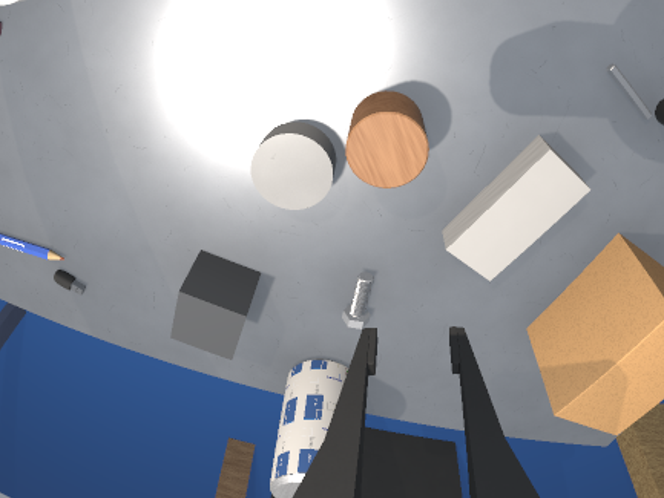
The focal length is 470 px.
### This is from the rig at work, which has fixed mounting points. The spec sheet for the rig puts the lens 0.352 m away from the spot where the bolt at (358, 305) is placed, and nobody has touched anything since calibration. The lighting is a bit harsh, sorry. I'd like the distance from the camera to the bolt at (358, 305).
0.352 m

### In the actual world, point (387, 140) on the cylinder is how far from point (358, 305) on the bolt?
about 0.147 m

